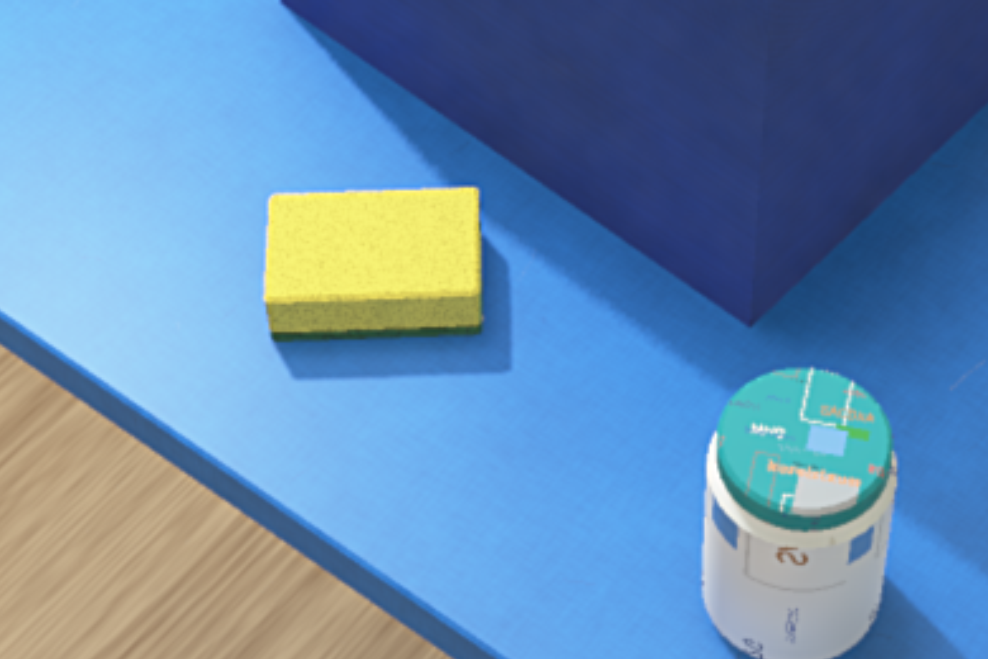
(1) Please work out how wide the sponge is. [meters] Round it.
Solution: 0.09
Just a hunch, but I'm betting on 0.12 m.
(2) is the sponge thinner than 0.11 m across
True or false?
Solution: true
